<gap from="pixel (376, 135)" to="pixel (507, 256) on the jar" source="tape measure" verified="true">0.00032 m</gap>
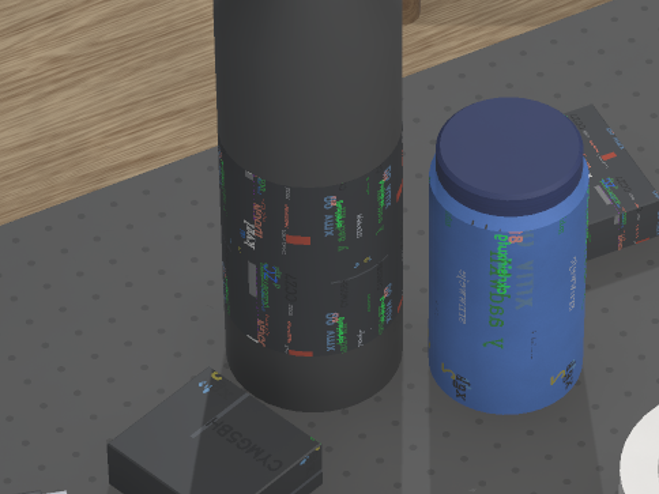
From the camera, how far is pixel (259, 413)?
about 2.52 m
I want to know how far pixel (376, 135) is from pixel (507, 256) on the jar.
About 0.09 m, going by the photo. Is 0.00032 m a typo?
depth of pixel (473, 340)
about 2.52 m
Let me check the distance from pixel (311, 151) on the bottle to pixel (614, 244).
about 0.25 m
